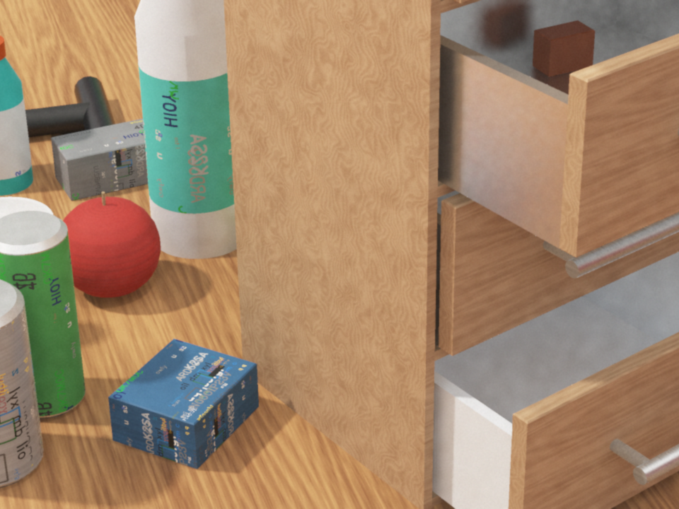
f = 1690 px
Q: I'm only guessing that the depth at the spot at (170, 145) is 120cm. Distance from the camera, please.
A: 125cm
